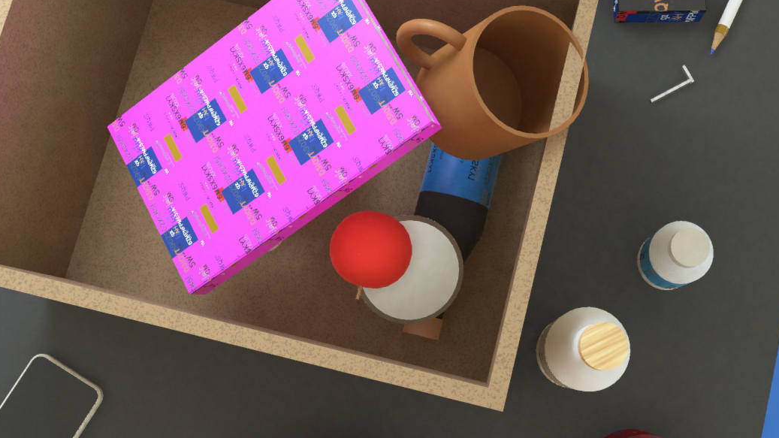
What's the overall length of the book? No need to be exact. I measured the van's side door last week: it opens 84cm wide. 21cm
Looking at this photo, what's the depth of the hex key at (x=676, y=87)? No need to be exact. 88cm
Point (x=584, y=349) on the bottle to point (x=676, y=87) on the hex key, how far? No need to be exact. 34cm
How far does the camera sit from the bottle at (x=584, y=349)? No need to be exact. 62cm
